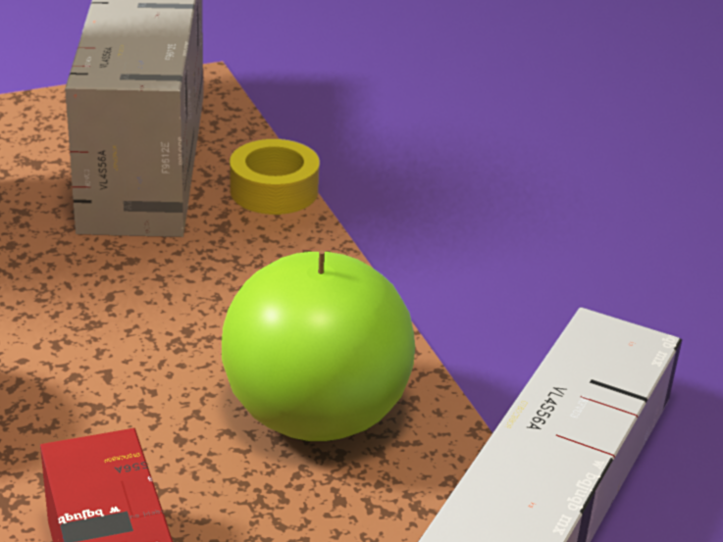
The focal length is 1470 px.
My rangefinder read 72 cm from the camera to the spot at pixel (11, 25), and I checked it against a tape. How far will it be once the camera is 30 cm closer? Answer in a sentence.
Going by the figure you gave, it's 42 cm.
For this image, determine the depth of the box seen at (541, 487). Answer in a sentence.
That's 42.1 cm.
